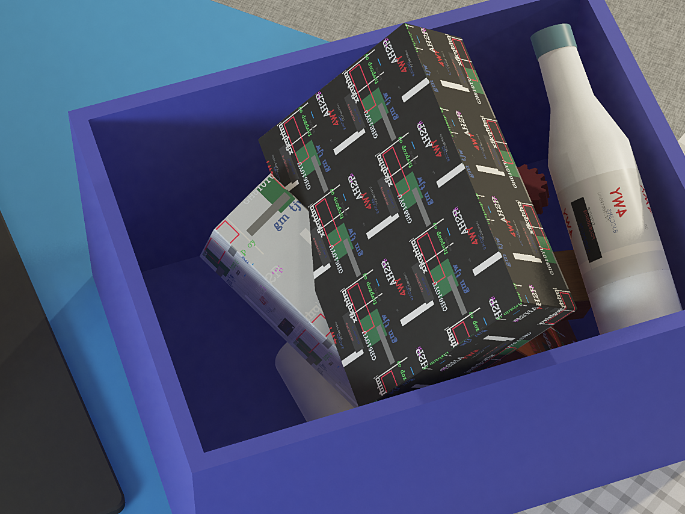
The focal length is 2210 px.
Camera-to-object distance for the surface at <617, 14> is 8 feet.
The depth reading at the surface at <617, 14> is 8 feet.
